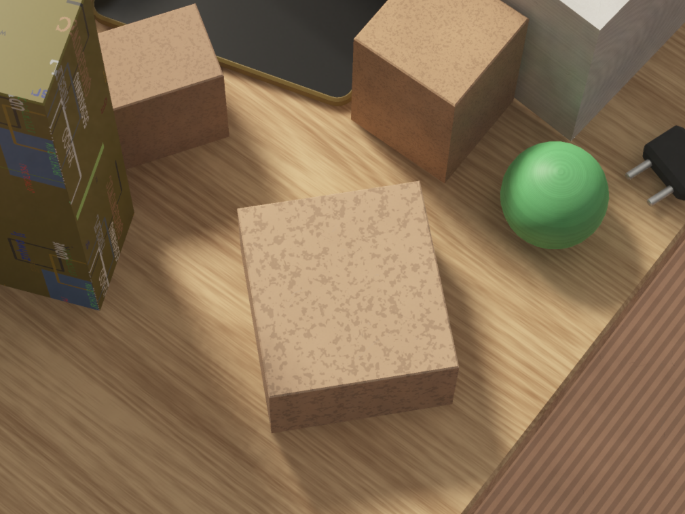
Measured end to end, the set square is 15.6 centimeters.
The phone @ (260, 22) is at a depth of 108.8 centimeters.
